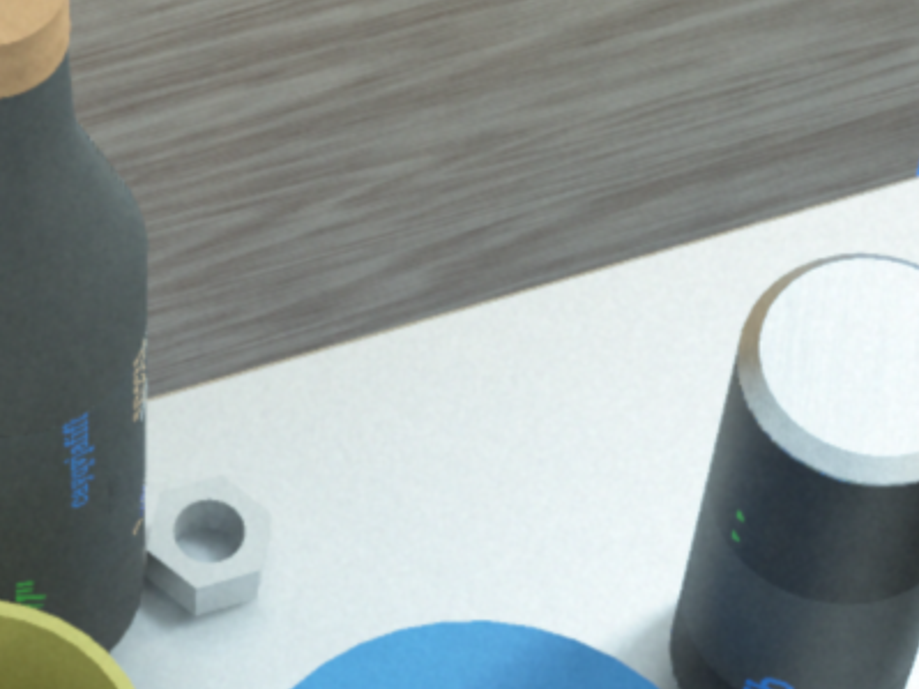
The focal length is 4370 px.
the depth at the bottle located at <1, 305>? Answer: 846 mm.
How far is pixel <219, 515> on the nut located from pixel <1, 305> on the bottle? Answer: 159 mm.
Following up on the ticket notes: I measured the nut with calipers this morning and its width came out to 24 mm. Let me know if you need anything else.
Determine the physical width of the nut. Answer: 24 mm.
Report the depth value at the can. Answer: 790 mm.
